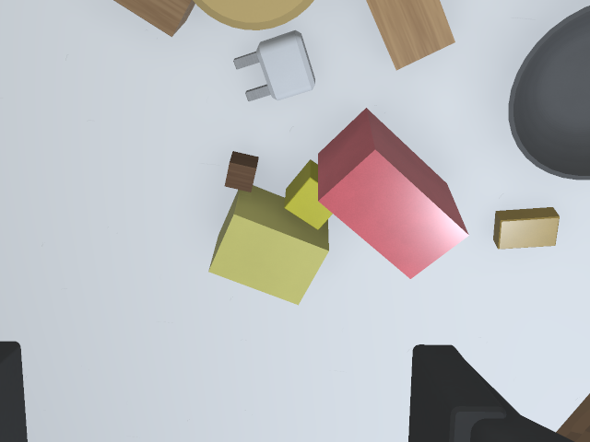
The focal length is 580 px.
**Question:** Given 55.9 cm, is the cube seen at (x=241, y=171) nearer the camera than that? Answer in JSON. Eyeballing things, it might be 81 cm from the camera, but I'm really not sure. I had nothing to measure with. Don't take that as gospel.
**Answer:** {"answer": true}

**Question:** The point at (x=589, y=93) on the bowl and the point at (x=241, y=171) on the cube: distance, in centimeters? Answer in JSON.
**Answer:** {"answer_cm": 22.6}

